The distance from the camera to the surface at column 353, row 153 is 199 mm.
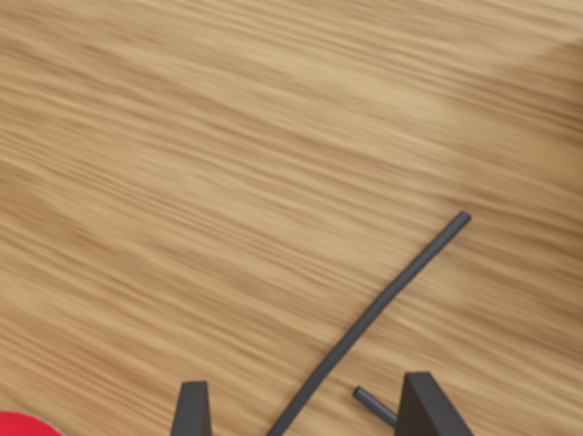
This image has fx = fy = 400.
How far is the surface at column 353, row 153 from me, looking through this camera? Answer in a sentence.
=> The stated value is 199 mm.
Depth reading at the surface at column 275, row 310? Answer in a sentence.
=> The camera is 180 mm from the surface at column 275, row 310.
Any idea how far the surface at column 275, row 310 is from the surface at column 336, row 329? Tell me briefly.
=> Straight line: 28 mm.
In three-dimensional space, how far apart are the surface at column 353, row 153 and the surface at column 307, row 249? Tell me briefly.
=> 52 mm
